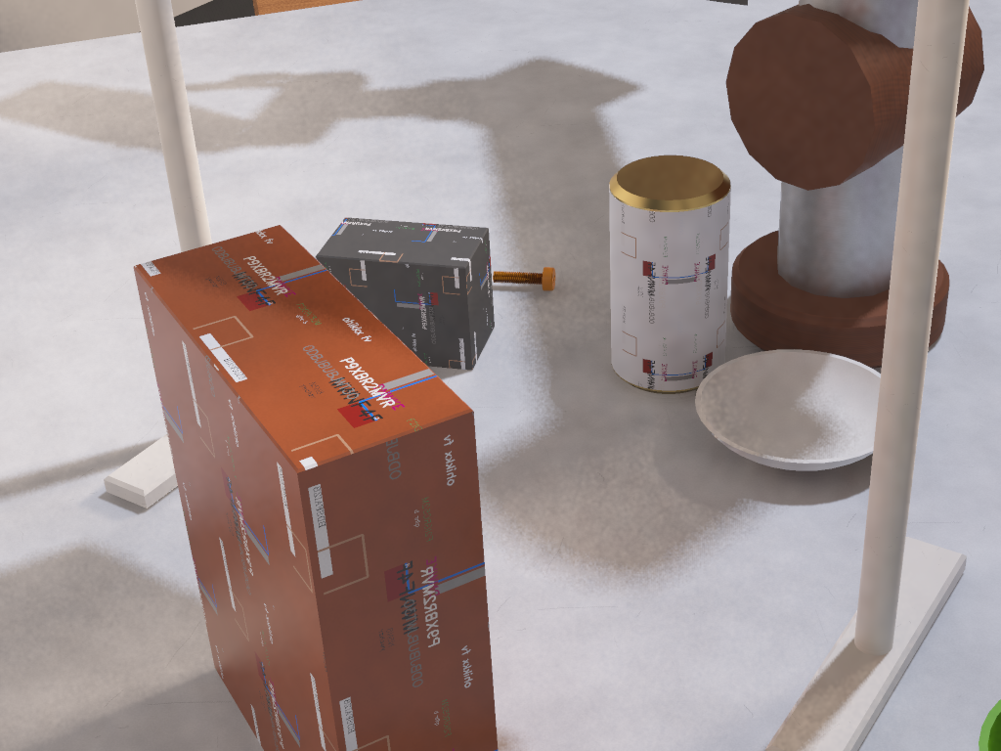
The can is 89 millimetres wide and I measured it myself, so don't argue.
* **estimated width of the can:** 89 millimetres
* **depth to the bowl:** 1152 millimetres
